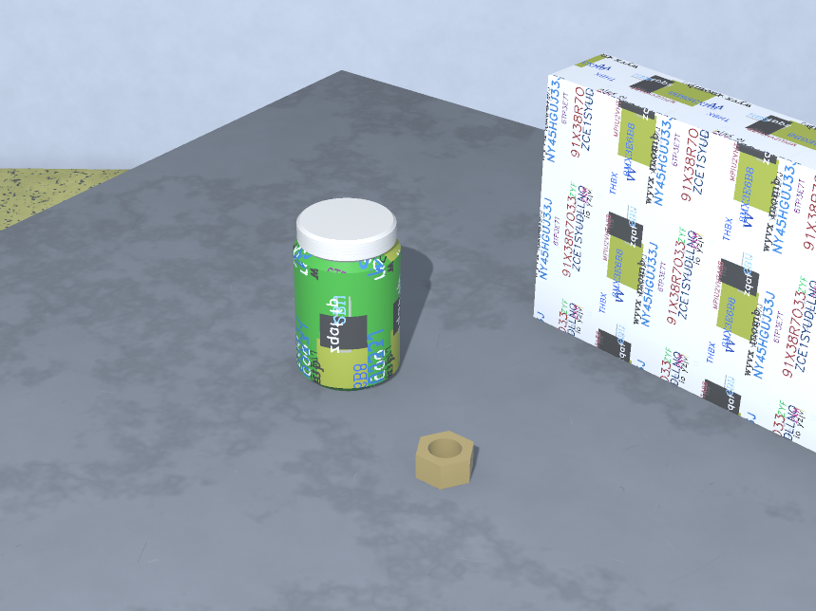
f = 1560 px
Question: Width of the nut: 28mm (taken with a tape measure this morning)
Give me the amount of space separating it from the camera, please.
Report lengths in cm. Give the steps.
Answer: Physical size: about 2.8 cm (from the question)
Opposite edges: (416, 458), (472, 461)
Apparent size = sqrt((472 - 416)^2 + (461 - 458)^2) = 56 px
Distance = focal length * physical size / apparent size = 1560 * 2.8 / 56 = 78.0 cm
